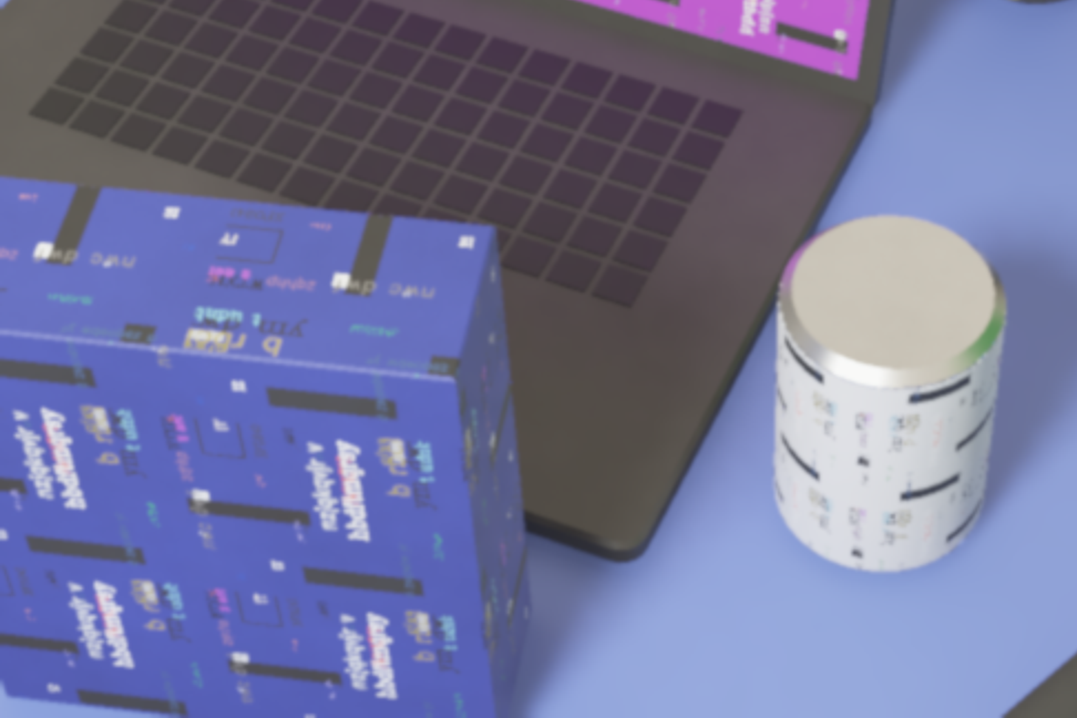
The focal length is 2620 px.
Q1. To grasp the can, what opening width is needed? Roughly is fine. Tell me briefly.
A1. For the can, the width is 7cm.

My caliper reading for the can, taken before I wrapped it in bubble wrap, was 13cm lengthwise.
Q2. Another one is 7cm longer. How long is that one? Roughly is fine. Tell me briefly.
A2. That would be 20cm.

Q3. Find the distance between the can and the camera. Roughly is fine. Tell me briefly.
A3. The can has a depth from the camera of 86cm.

